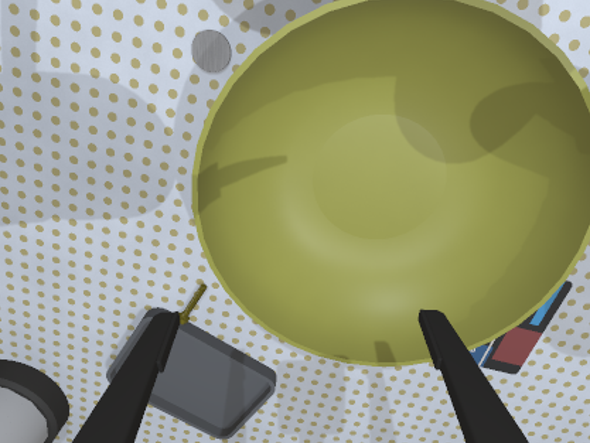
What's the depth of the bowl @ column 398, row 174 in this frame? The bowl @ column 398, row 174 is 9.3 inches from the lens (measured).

9.3 inches.

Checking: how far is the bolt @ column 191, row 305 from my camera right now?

11.4 inches.

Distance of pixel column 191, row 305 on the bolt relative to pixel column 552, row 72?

10 inches.

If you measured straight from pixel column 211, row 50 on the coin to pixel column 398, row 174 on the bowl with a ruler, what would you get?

5 inches.

